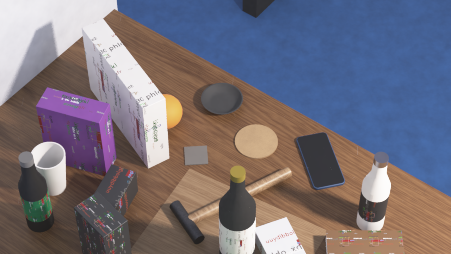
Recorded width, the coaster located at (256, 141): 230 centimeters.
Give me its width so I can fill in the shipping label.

About 10 centimeters, going by the photo. Is 230 centimeters a typo?

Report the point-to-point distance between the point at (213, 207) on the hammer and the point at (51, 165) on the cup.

38 centimeters

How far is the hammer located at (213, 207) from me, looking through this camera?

239 centimeters

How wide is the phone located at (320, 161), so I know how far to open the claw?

8 centimeters

